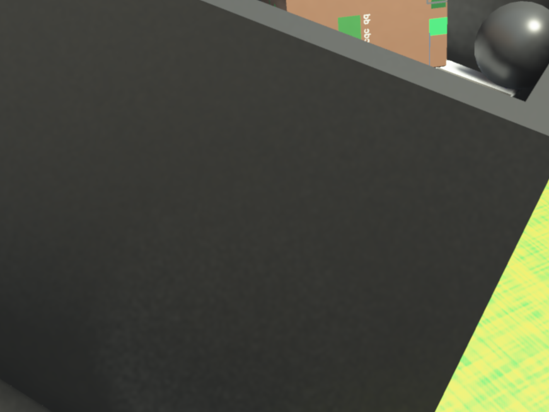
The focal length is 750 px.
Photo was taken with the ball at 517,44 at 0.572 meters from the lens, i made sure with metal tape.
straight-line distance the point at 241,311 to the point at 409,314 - 0.073 meters
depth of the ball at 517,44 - 0.572 meters
